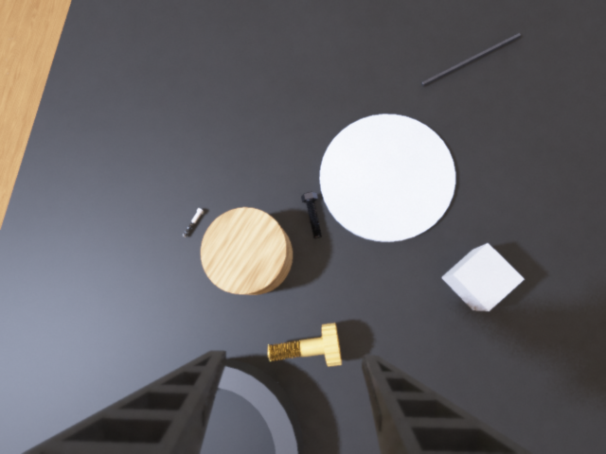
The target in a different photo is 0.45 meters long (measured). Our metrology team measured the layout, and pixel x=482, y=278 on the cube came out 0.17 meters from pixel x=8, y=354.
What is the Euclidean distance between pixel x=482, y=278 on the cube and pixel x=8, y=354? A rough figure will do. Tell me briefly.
It comes to 0.17 meters.
